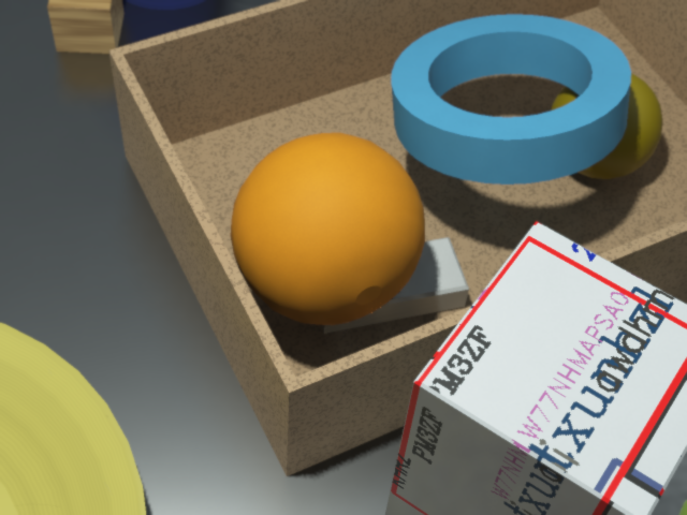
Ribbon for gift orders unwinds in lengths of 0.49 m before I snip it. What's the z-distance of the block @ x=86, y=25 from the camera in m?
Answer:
It's roughly 0.609 m from the lens.
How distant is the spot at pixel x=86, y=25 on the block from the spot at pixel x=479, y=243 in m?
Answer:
Roughly 0.245 m.
